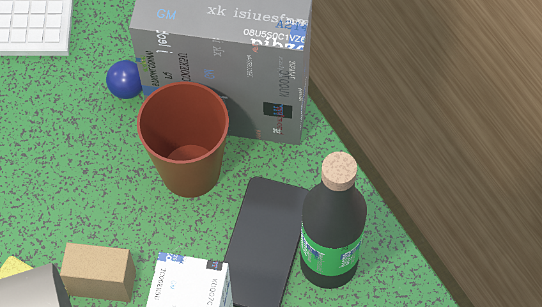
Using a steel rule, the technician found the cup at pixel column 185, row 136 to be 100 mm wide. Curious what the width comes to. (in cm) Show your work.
Physical size = 10.0 cm (as stated)
No estimate is needed, so the answer is 10.0 cm.
